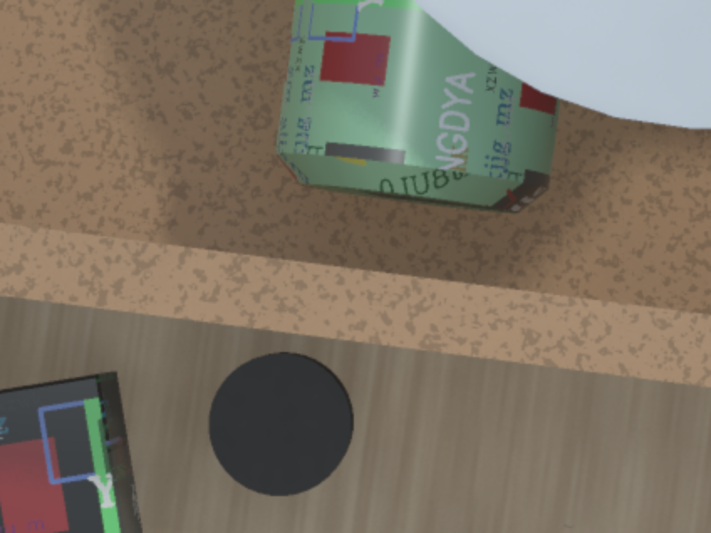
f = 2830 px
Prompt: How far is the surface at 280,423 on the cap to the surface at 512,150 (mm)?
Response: ~88 mm

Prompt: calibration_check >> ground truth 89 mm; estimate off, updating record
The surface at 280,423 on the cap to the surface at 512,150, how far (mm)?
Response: 89 mm, as you mentioned.

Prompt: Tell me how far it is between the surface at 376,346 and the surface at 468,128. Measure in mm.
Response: 82 mm

